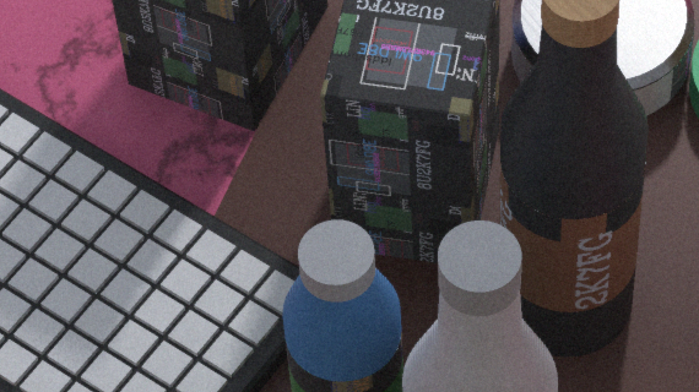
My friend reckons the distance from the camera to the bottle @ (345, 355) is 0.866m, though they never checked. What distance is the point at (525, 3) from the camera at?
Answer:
Around 1.272m
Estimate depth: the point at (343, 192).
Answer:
Around 1.203m
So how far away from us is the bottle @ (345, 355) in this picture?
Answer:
Around 1.089m
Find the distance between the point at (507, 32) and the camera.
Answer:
Around 1.307m
